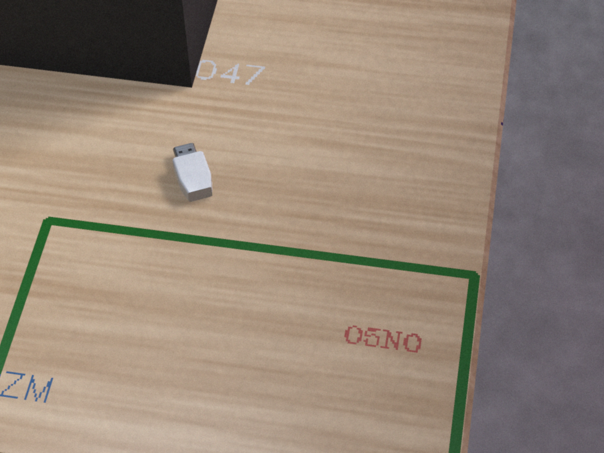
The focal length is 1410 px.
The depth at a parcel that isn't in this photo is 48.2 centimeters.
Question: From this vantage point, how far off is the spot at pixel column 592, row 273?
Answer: Approximately 144.8 centimeters.

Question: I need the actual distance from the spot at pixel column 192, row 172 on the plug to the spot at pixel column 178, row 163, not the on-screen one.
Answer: About 0.7 centimeters, straight-line.

